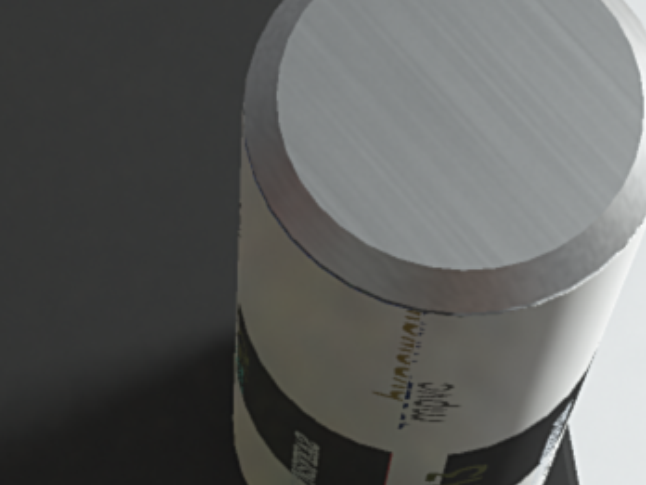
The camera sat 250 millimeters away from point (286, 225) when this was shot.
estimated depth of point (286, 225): 250 millimeters
